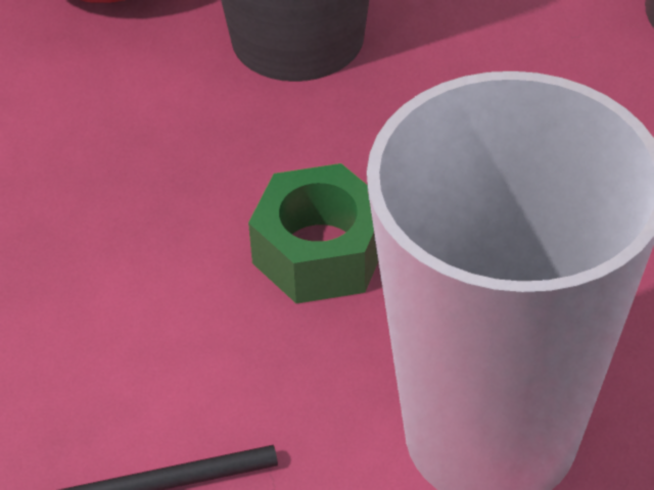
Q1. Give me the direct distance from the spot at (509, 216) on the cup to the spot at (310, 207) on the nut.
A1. I get 96 millimeters.

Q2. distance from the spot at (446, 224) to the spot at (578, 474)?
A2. That's roughly 86 millimeters.

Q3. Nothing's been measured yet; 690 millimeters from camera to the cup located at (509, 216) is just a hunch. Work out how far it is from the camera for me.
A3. The depth is 429 millimeters.

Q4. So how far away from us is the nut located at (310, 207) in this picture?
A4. 507 millimeters from the camera.

